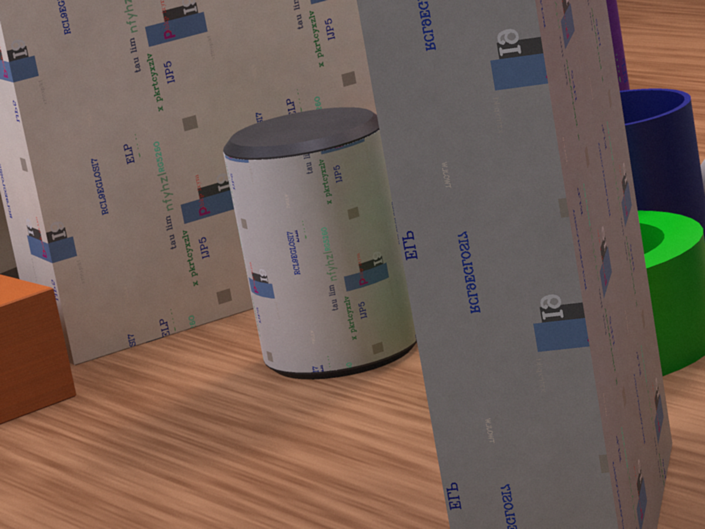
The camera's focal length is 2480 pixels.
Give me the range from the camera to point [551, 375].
77.7 cm, roughly.
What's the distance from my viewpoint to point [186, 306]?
Maybe 123.7 cm.
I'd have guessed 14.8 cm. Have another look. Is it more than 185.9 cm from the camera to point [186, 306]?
no
